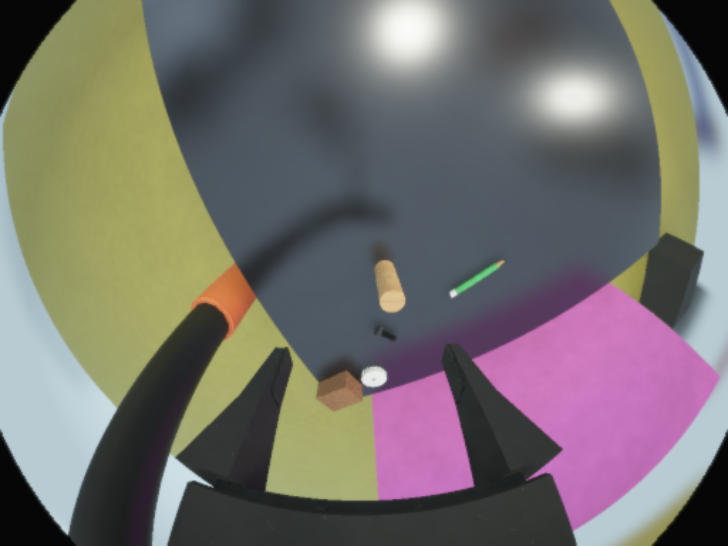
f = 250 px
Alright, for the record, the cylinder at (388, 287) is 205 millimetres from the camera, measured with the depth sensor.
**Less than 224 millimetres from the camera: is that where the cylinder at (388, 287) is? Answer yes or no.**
Yes.

